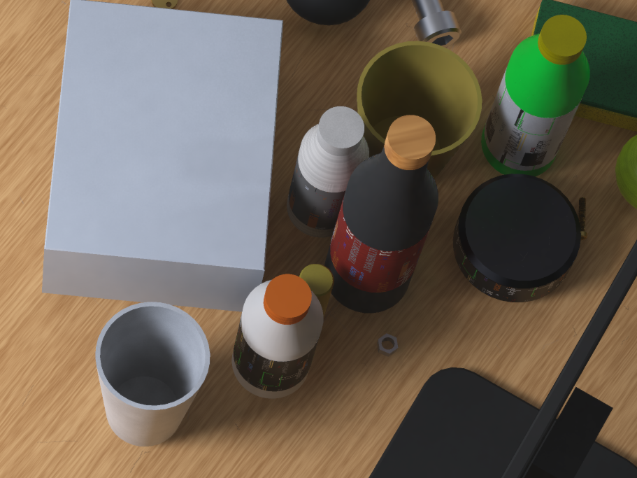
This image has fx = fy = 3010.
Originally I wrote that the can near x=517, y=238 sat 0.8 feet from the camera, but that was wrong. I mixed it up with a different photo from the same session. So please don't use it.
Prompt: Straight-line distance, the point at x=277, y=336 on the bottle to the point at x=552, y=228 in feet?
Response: 0.8 feet

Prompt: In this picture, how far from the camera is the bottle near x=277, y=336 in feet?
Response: 6.4 feet or so.

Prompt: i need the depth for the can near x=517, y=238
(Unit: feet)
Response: Close to 6.8 feet.

